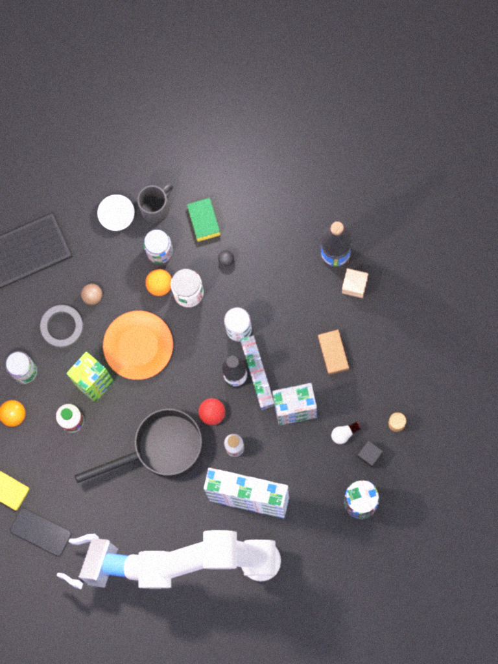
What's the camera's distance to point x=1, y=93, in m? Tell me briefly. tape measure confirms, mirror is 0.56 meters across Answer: Close to 5.02 meters.
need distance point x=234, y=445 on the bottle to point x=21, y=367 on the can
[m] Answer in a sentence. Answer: They're about 0.58 meters apart.
